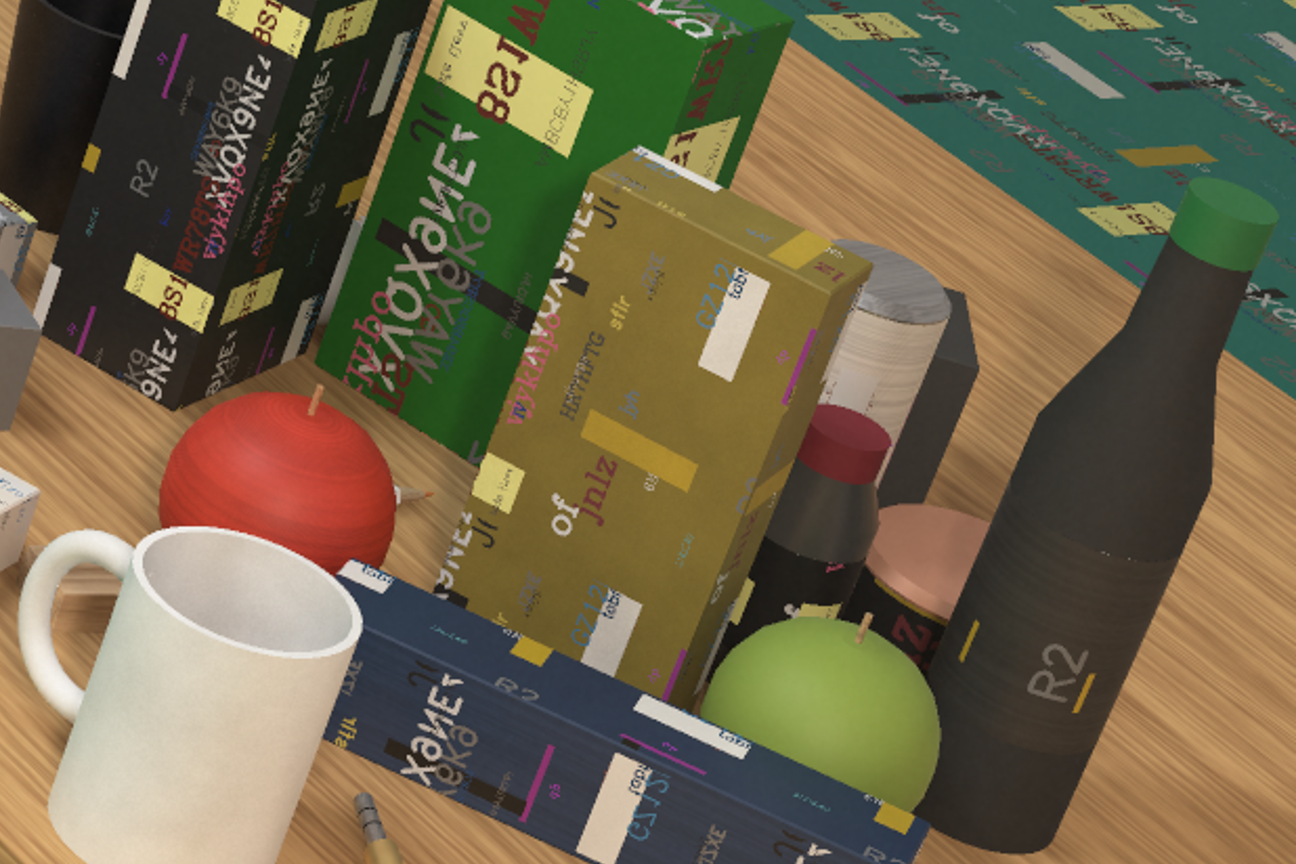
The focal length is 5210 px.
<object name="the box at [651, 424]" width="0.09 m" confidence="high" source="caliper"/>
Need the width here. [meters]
0.09 m
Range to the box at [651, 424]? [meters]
approx. 1.61 m
